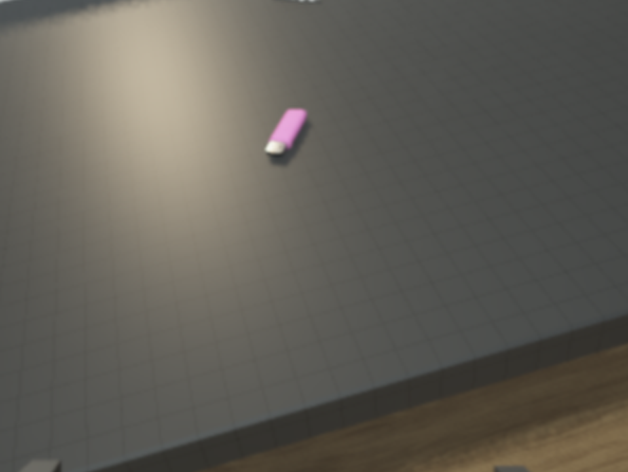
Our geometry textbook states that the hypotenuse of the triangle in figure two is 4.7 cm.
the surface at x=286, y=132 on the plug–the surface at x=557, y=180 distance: 18.9 cm
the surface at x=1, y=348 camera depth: 38.7 cm
